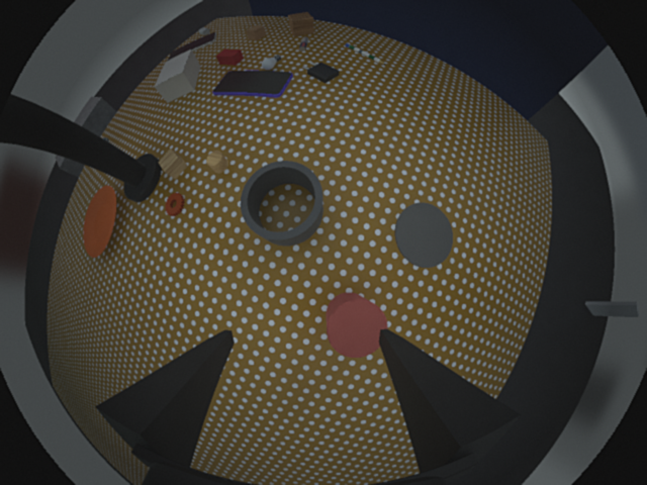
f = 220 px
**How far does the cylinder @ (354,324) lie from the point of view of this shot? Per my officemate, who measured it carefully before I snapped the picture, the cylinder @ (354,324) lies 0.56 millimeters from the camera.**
Roughly 176 millimeters. The 0.56 millimeters figure must have the wrong number or unit.

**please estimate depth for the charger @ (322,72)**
Approx. 298 millimeters.

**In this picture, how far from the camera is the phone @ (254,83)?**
Approx. 303 millimeters.

